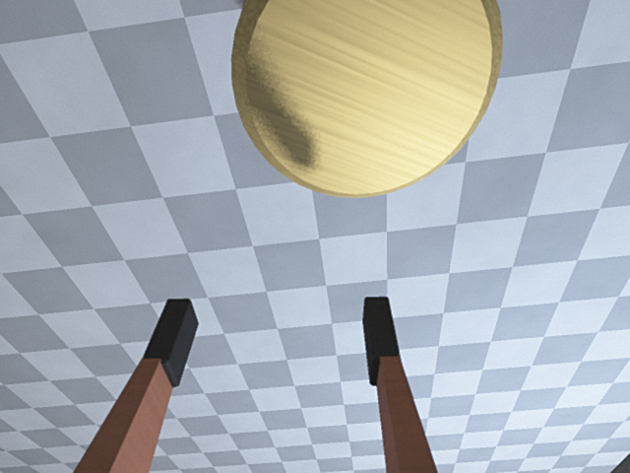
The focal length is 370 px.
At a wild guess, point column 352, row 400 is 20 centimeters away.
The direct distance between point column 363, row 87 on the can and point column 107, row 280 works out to 28 centimeters.
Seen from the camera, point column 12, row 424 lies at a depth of 44 centimeters.
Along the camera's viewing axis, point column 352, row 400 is 43 centimeters out.
